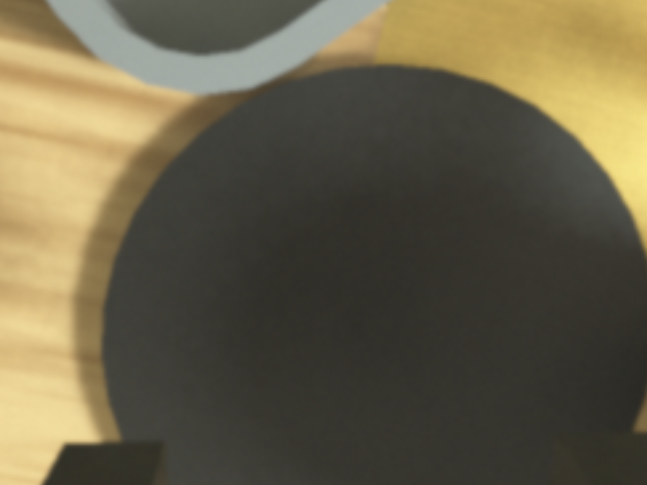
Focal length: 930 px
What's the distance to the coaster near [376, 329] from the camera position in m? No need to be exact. 0.17 meters
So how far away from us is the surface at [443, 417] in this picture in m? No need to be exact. 0.18 meters
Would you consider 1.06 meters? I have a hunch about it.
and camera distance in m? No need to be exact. 0.18 meters
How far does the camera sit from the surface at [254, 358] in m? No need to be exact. 0.17 meters
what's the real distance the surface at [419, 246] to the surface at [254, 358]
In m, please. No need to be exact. 0.04 meters
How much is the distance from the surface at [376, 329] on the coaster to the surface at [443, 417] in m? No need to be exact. 0.02 meters
